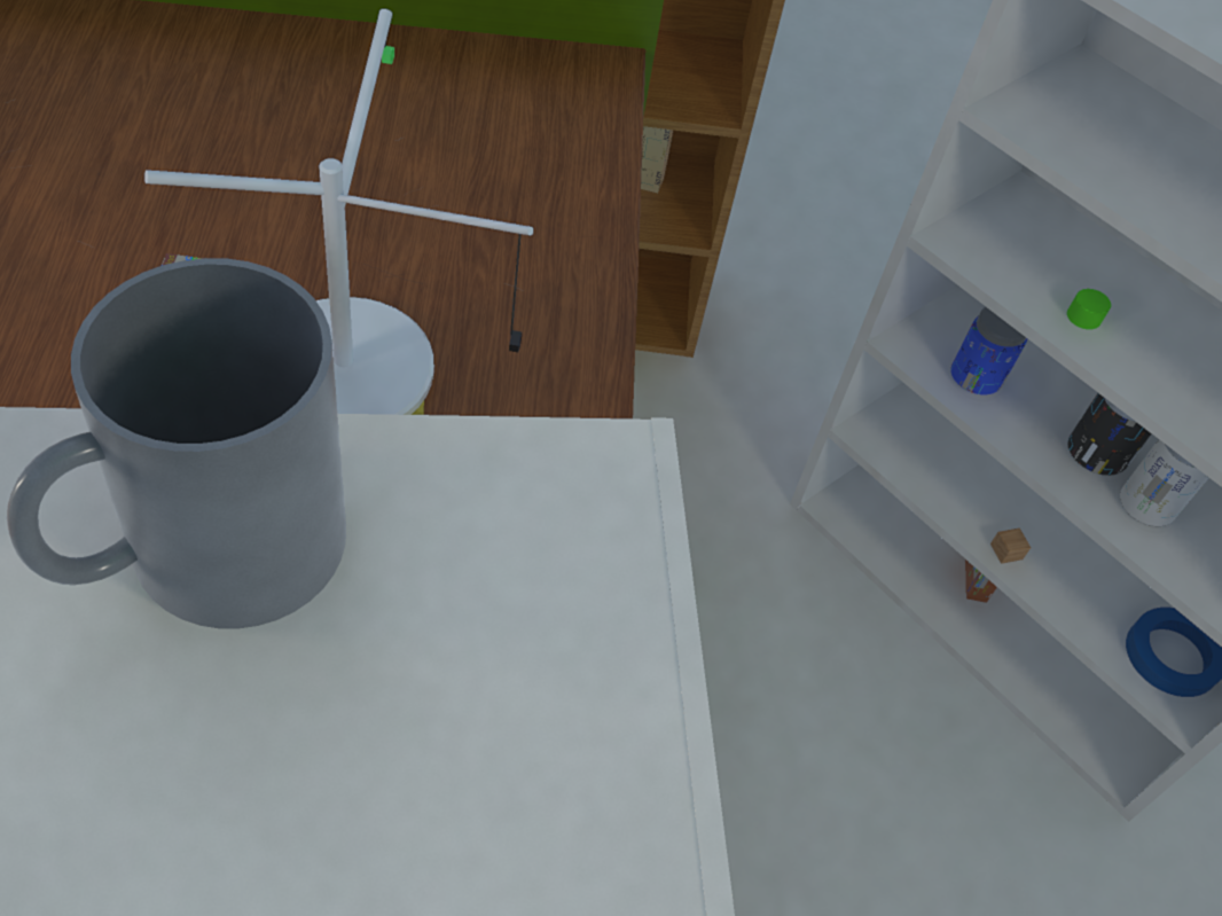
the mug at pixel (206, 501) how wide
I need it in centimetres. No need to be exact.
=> 10
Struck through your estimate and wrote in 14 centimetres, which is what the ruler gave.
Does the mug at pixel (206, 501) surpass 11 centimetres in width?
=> yes
